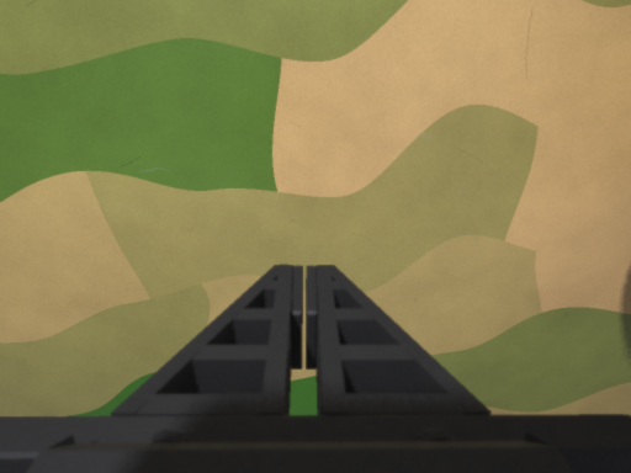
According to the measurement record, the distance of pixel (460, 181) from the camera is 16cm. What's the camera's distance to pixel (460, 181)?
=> 16cm.
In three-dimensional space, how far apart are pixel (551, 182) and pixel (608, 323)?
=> 9cm.
